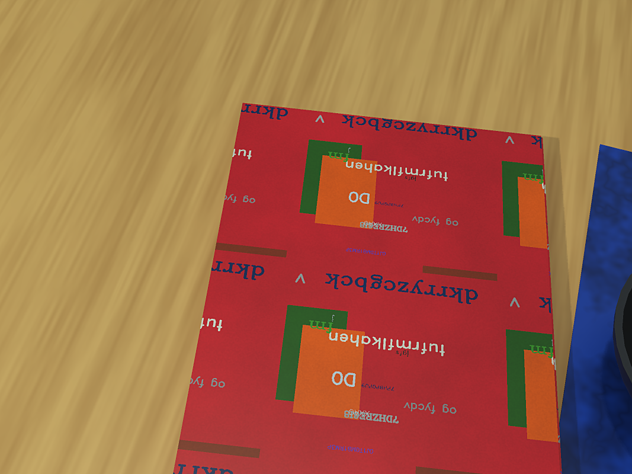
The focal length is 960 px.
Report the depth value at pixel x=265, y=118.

44.1cm

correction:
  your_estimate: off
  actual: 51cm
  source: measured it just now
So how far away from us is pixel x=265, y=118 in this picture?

51cm

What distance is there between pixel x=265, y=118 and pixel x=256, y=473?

19.7cm

